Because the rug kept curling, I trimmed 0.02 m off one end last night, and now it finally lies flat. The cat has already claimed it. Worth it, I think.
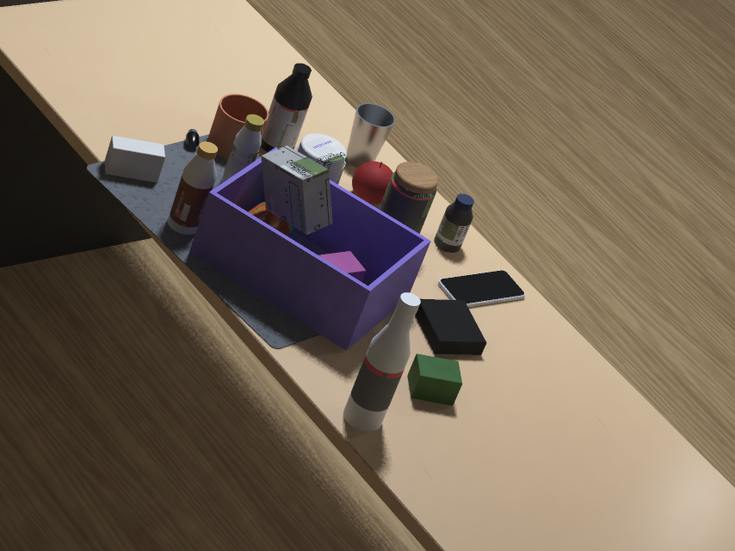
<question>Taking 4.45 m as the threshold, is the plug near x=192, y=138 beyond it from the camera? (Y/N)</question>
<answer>N</answer>
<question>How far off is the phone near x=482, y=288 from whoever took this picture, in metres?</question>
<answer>3.74</answer>
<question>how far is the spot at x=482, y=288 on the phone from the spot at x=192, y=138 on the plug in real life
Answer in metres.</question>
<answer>0.54</answer>
